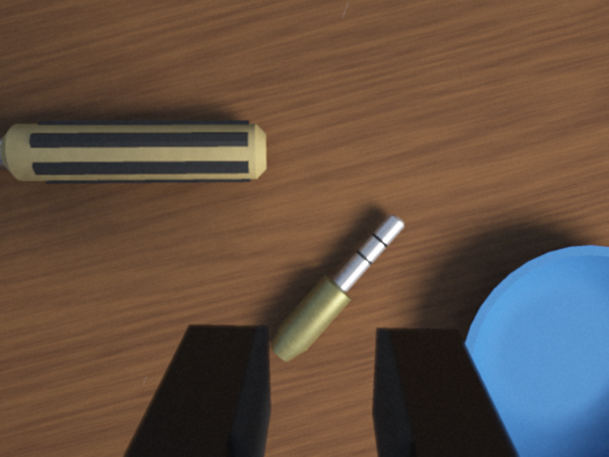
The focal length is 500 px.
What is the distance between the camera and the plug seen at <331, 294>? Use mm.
~158 millimetres
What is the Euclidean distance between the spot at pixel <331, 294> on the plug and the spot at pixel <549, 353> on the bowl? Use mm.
~80 millimetres
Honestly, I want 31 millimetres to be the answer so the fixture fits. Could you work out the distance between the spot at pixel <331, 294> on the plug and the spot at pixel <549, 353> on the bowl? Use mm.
~80 millimetres
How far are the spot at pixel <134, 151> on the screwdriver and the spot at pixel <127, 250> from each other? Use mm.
~37 millimetres
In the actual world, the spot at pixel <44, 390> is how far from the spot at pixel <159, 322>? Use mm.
~45 millimetres
